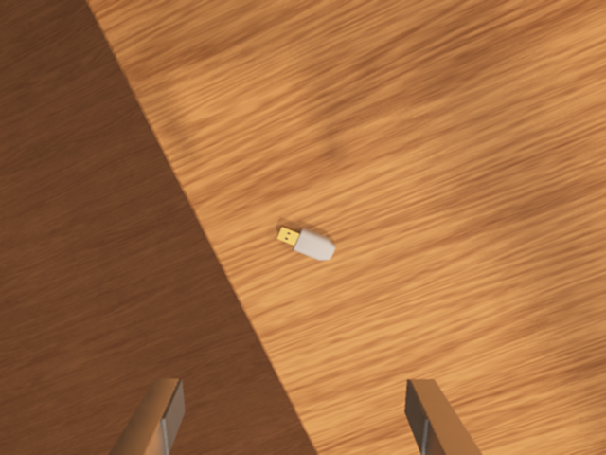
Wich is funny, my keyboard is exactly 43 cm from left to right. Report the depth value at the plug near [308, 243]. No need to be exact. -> I'd say 23 cm.
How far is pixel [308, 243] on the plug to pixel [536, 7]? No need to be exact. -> Approximately 18 cm.
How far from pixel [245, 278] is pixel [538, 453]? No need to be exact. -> 25 cm
